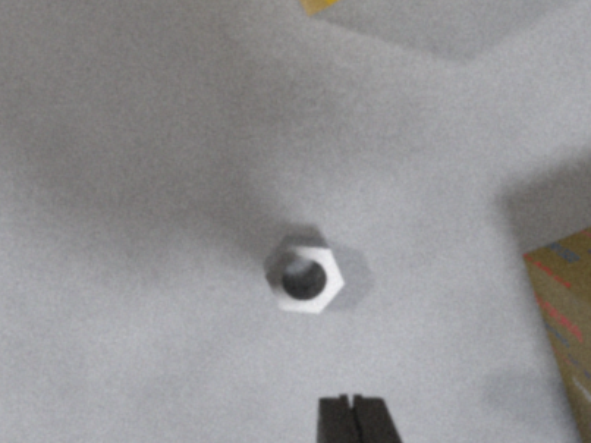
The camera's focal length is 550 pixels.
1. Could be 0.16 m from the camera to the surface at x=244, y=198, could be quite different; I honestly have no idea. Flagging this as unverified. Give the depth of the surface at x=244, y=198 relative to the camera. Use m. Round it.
0.13 m
